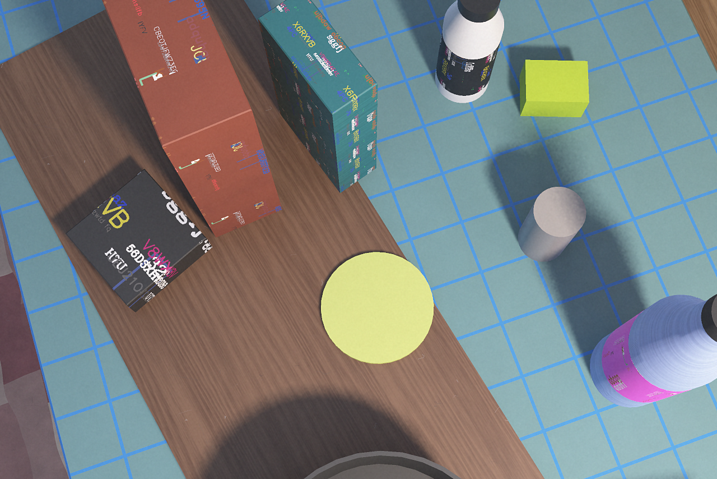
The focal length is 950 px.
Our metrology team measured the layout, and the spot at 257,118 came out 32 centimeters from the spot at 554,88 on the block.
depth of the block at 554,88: 100.2 centimeters.
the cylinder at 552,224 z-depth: 90.4 centimeters.
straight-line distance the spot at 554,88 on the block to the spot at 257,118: 32 centimeters.
